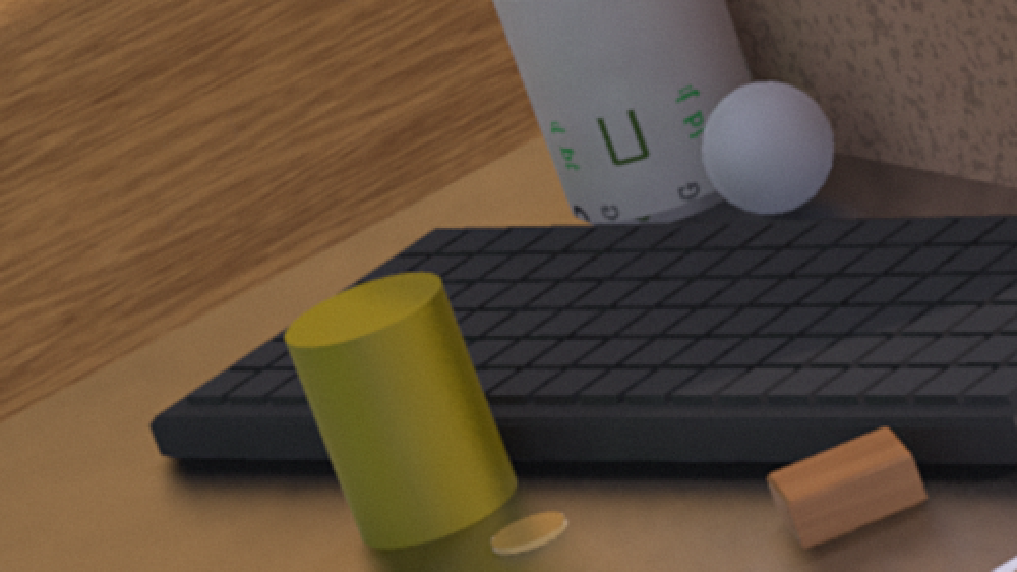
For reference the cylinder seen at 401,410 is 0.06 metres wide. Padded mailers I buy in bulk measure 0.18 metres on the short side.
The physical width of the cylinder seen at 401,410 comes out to 0.06 metres.
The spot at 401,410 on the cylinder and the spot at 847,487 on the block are 0.21 metres apart.
